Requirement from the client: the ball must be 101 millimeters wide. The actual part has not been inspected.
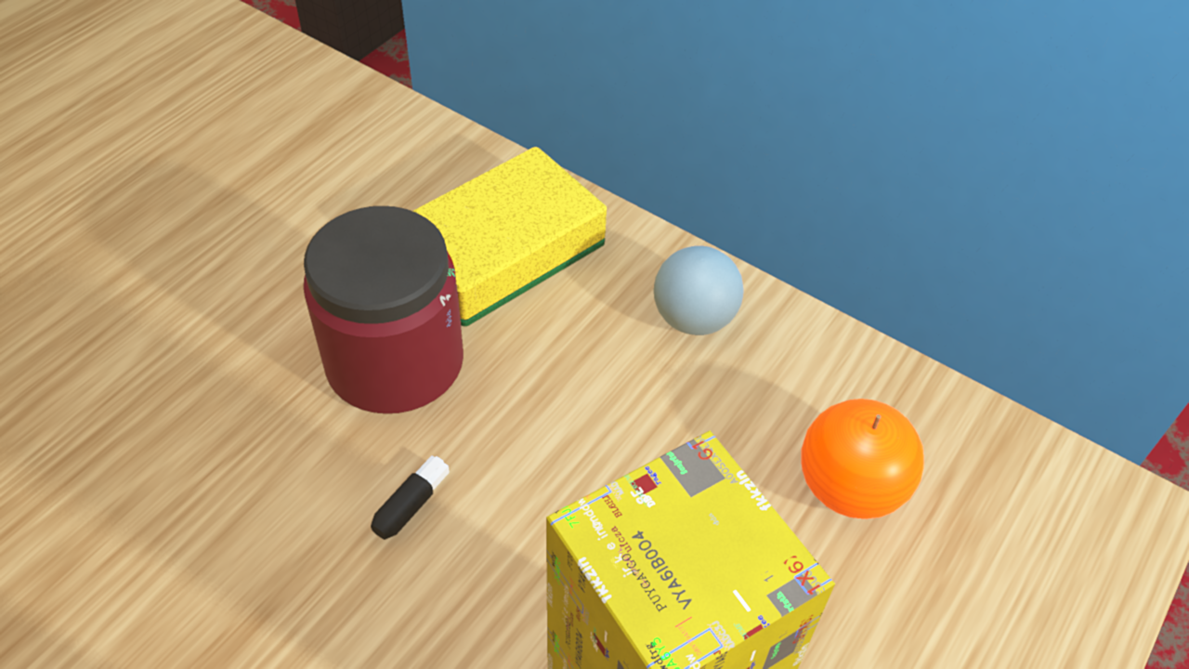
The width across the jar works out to 78 millimeters.
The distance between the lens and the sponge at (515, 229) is 685 millimeters.
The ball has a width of 52 millimeters.
